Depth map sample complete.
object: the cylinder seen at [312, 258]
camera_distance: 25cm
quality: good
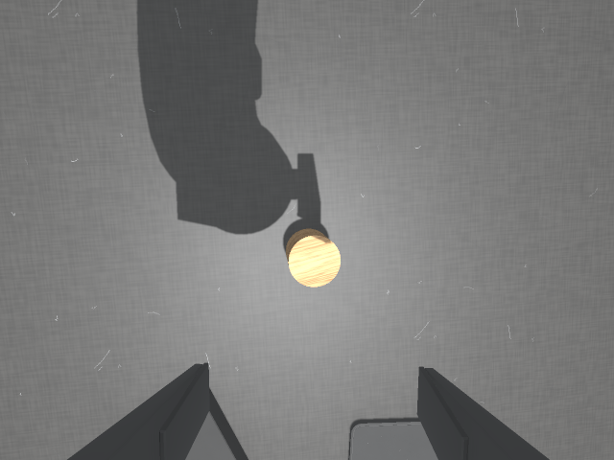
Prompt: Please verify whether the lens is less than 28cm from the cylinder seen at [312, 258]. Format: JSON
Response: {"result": true}

